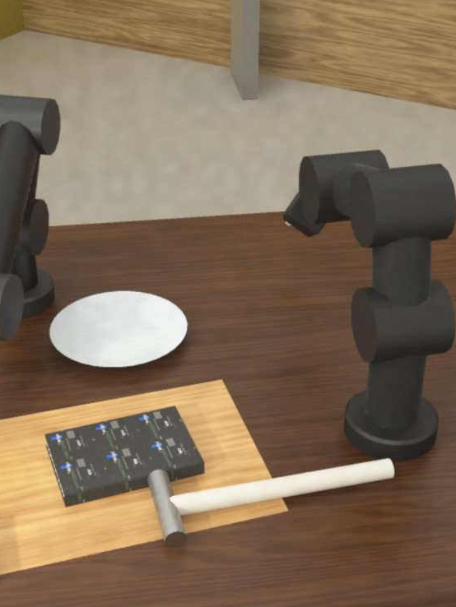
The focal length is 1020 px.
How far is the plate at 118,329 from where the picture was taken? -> 5.2 feet
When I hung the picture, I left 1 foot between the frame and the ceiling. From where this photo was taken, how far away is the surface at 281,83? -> 14.9 feet
